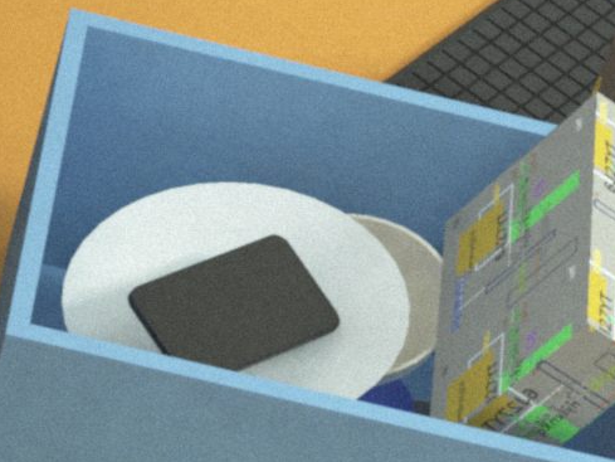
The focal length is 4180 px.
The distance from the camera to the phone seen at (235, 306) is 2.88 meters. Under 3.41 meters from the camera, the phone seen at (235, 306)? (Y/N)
Y
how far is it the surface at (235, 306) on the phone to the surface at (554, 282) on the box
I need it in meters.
0.22 meters
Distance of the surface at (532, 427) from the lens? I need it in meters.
2.82 meters
